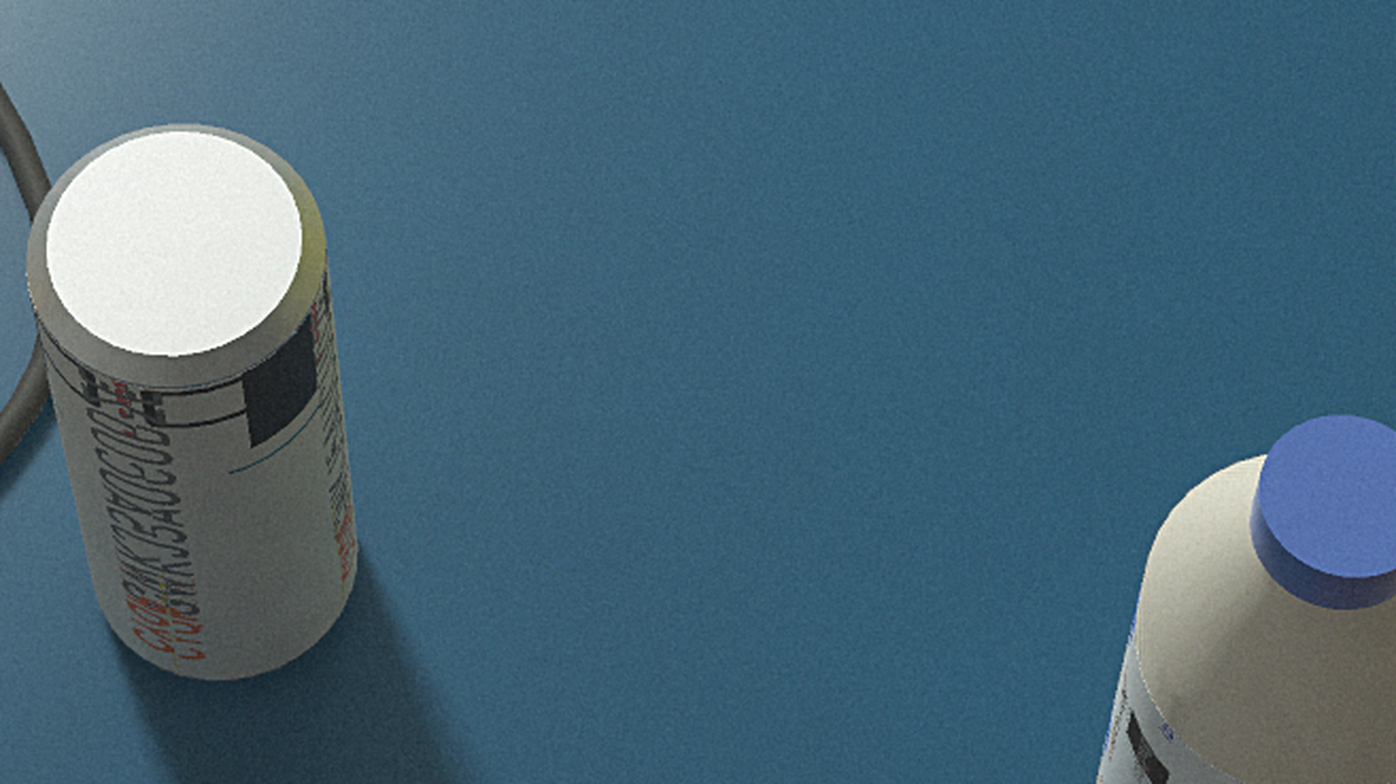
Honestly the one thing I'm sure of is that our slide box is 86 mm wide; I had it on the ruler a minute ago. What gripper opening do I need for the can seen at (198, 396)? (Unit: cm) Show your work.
Distance: about 82.7 cm
Endpoints: (60, 426), (339, 379)
Apparent size = sqrt((339 - 60)^2 + (426 - 379)^2) = 283 px
Focal length: about 4570 px
True size = distance * apparent size / focal length = 82.7 * 283 / 4570 = 5.1 cm
